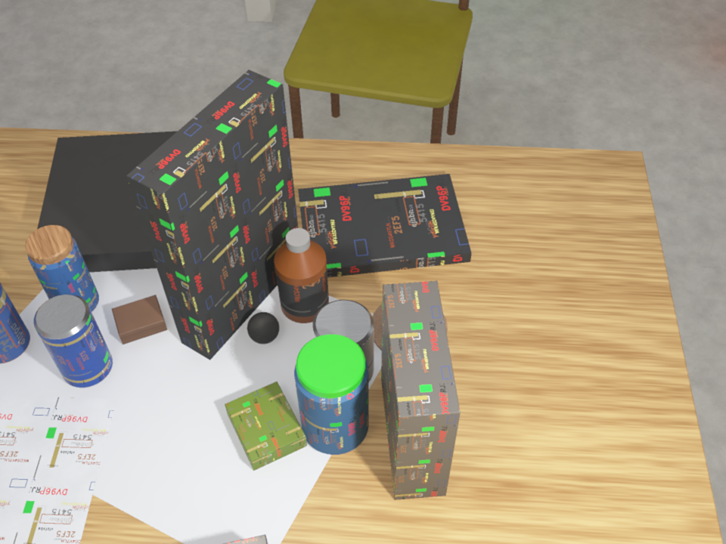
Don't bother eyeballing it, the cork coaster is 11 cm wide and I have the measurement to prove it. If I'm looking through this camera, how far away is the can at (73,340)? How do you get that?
True span ≈ 6.4 cm
Edge pixels: (49, 353), (98, 328)
Span in pixels = √((98 - 49)² + (353 - 328)²) = 55 px
Focal length ≈ 830 px
Distance = focal length × true span / span in pixels = 830 × 6.4 / 55 = 96.6 cm
